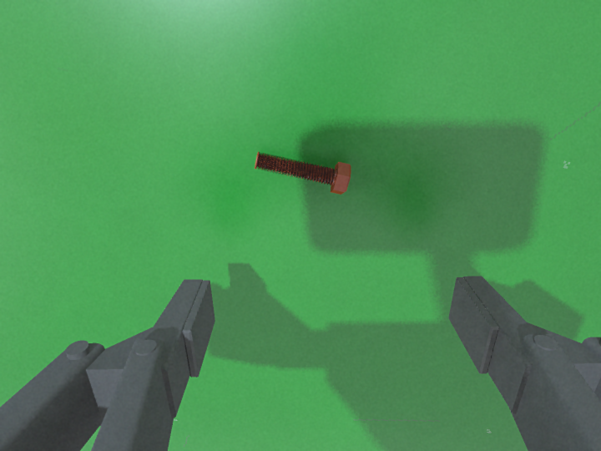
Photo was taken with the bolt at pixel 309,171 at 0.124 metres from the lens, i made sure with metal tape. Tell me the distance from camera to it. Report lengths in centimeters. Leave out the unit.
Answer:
12.4
